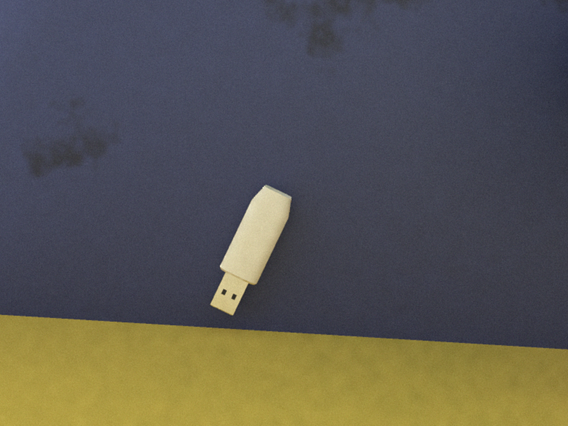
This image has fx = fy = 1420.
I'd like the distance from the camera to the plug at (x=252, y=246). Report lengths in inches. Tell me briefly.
17.7 inches from the camera.
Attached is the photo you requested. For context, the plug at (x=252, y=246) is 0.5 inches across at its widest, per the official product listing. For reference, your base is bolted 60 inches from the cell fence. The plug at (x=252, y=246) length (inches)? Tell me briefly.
1.7 inches end to end.
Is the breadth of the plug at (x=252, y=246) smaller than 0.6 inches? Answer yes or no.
Yes
